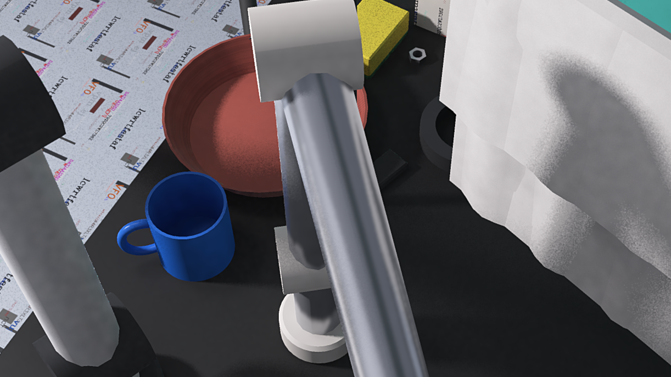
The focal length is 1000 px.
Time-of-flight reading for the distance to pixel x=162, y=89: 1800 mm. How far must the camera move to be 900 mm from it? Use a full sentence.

Going by the figure you gave, it's 900 mm.

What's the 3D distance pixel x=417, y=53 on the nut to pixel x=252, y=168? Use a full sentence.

Measured point to point, pixel x=417, y=53 on the nut and pixel x=252, y=168 are 232 mm apart.

